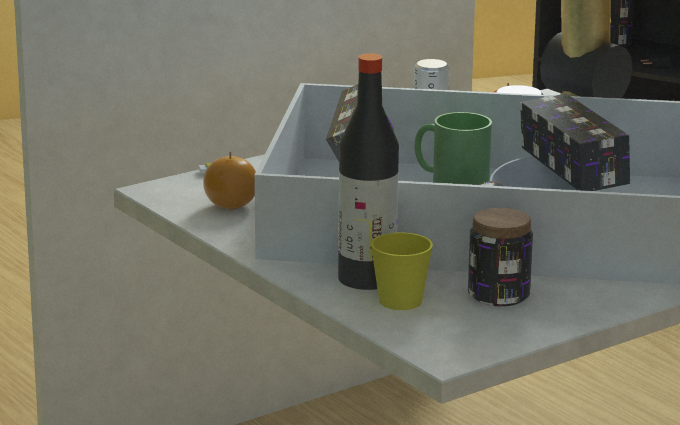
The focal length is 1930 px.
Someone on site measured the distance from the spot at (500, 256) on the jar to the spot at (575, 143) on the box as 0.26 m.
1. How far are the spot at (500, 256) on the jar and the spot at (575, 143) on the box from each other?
0.26 m
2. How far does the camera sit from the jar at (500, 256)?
2.41 m
